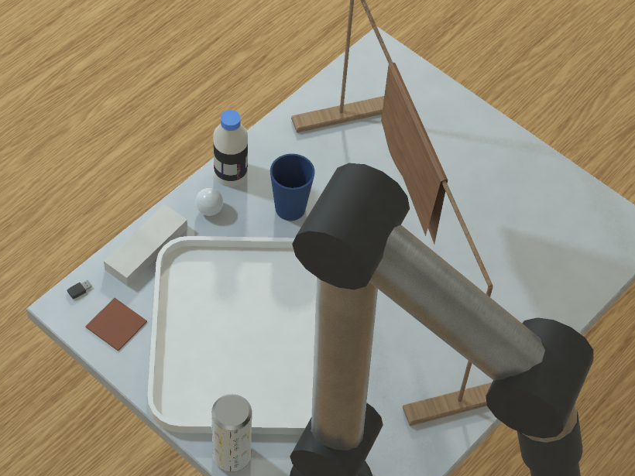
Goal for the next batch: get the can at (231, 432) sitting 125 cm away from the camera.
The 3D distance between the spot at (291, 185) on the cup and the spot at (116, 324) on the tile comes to 35 cm.
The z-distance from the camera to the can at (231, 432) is 189 cm.
